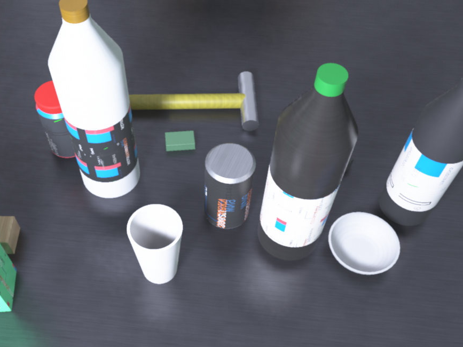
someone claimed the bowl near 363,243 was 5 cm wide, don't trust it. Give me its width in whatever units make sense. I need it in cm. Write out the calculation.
Distance from the camera ≈ 75.6 cm
Endpoints: (329, 234), (399, 252)
Span in pixels = √((399 − 329)² + (252 − 234)²) = 72 px
Focal length ≈ 550 px
Real span = distance from the camera × span in pixels / focal length = 75.6 × 72 / 550 = 9.9 cm
